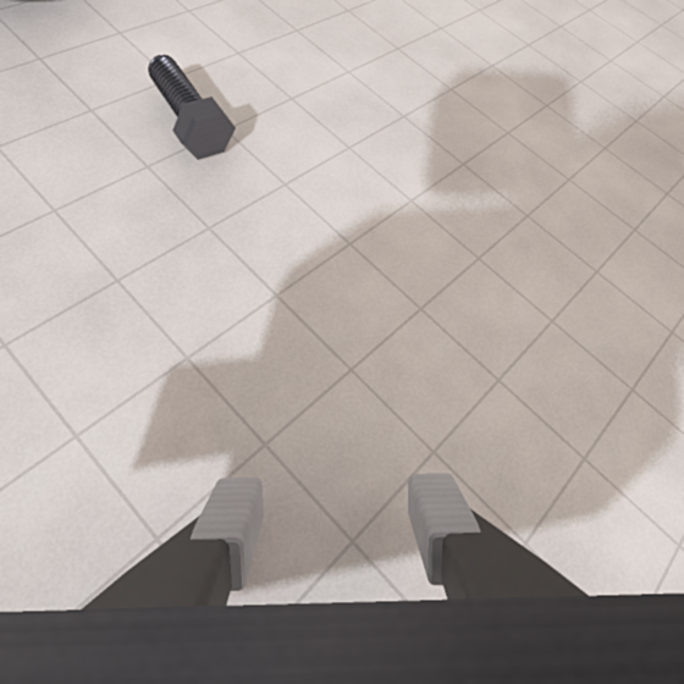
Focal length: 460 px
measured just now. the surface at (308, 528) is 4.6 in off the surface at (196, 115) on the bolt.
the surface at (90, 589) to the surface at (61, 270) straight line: 3.1 in
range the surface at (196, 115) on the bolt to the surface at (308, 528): 4.6 in
